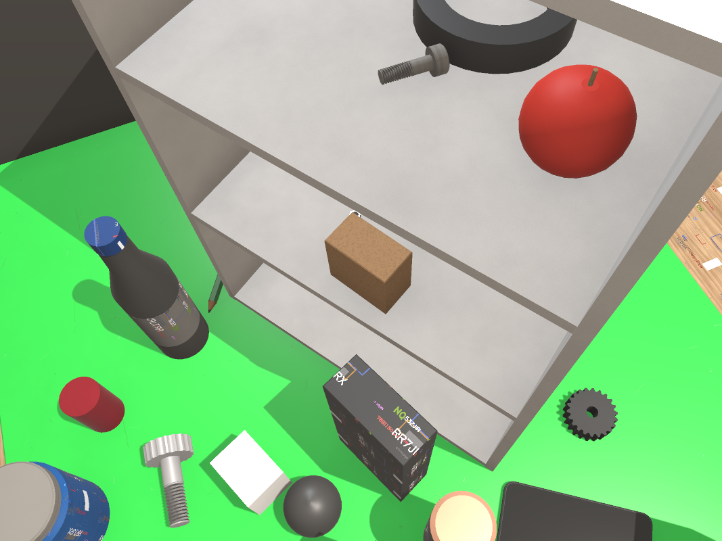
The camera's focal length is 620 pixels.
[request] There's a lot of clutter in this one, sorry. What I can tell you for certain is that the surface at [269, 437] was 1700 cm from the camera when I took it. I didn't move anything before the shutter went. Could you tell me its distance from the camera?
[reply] 1700 cm can't be right. It looks like about 67 cm.
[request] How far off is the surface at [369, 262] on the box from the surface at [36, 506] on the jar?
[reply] about 35 cm
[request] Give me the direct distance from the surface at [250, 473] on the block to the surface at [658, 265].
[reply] about 52 cm
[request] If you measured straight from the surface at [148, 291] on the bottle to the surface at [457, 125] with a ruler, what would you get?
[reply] about 34 cm
